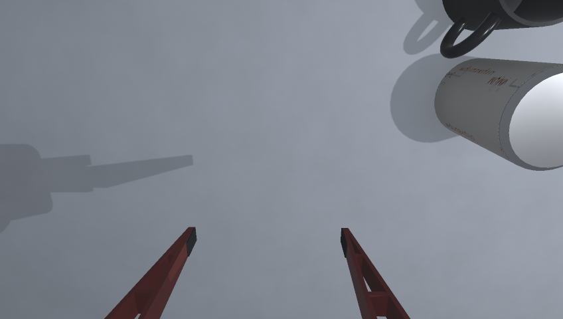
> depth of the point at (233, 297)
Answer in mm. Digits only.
407
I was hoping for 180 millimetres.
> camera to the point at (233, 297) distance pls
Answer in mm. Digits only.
407
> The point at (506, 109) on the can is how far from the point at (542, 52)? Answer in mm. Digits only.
147
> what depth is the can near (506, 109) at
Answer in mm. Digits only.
217
